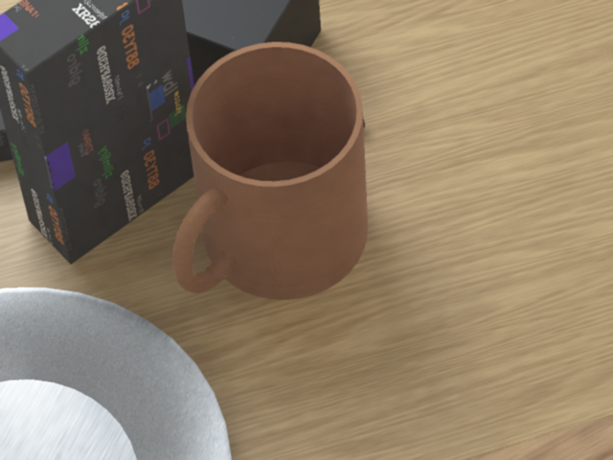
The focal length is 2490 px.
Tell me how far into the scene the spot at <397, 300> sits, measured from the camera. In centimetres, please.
128

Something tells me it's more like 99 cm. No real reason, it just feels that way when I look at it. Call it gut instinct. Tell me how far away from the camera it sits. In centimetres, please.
128

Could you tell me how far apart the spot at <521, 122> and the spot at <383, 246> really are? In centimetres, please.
11

